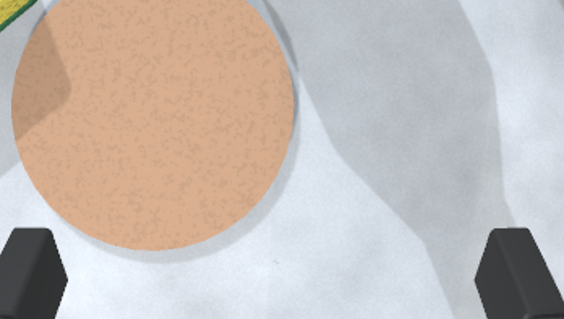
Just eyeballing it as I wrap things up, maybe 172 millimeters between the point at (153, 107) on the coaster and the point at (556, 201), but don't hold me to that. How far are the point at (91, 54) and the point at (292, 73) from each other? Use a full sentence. The point at (91, 54) and the point at (292, 73) are 70 millimeters apart.
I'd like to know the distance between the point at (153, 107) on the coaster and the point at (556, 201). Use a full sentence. The vector from the point at (153, 107) on the coaster to the point at (556, 201) has a length of 161 millimeters.
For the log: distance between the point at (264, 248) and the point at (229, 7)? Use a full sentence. Between the point at (264, 248) and the point at (229, 7), the distance is 87 millimeters.
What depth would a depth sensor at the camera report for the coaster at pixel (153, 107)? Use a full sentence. The z-distance from the camera to the coaster at pixel (153, 107) is 184 millimeters.
